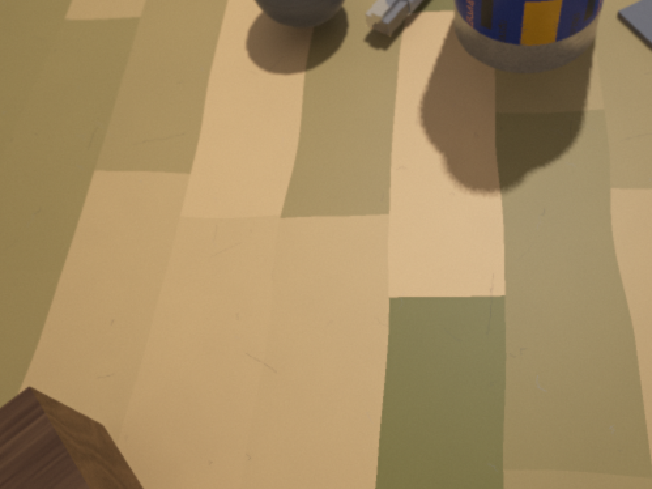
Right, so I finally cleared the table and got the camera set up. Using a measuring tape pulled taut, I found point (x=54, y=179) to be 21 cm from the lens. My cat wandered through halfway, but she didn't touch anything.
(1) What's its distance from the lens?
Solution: 21 cm
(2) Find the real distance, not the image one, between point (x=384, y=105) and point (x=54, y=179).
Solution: 10.3 cm
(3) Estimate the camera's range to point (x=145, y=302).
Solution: 18.4 cm
